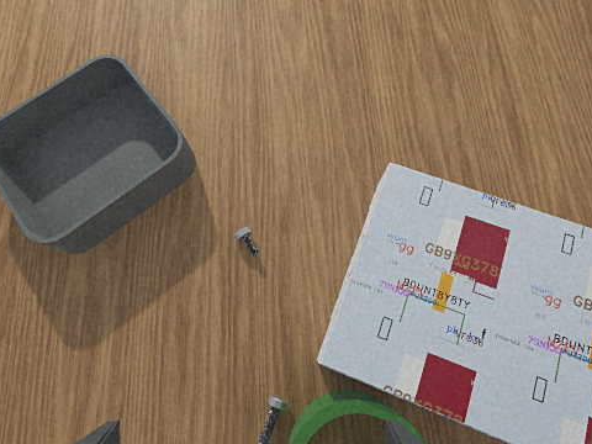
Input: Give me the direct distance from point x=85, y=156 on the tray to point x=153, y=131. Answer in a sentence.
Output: My estimate is 6.6 centimeters.
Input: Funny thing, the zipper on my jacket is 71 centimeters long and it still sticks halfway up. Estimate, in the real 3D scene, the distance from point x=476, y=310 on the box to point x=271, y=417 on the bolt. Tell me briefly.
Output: Around 16 centimeters.
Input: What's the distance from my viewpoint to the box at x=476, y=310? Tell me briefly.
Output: Approximately 24.8 centimeters.
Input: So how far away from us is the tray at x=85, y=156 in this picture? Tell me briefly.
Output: Looks like 34.2 centimeters.
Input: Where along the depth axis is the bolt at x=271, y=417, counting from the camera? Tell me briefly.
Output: Roughly 27.1 centimeters.
